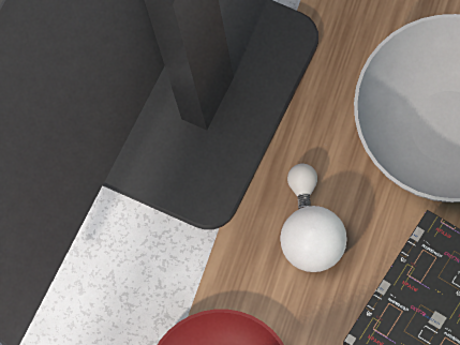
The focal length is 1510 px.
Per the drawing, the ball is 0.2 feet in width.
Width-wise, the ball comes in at 0.2 feet.
